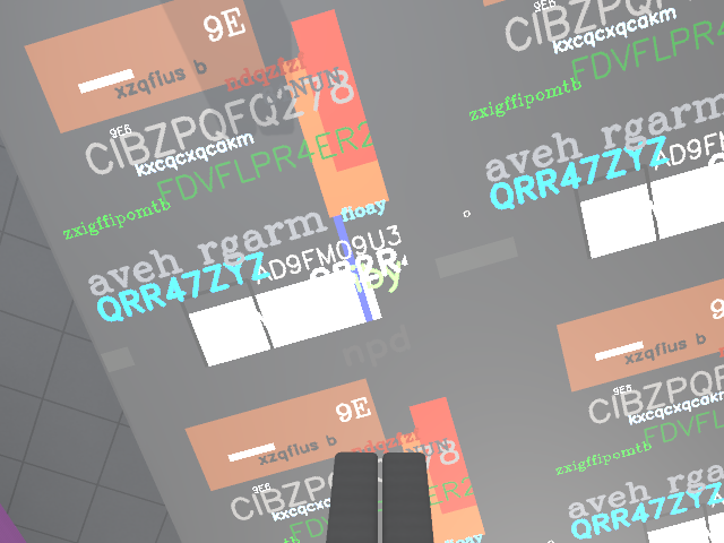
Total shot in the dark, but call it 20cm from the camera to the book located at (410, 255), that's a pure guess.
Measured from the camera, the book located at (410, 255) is 15cm away.
